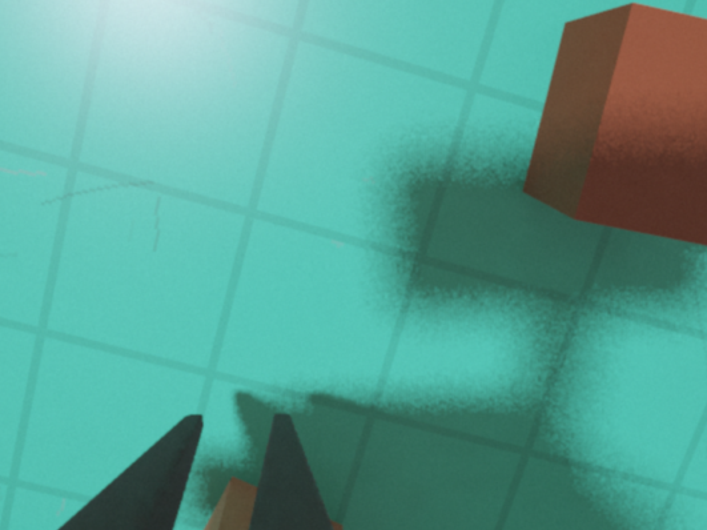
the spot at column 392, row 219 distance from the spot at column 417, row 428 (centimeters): 5.4
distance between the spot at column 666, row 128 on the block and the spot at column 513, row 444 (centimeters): 9.2
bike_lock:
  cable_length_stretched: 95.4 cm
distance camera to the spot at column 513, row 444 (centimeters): 18.9
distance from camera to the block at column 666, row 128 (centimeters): 13.3
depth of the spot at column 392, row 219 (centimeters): 17.5
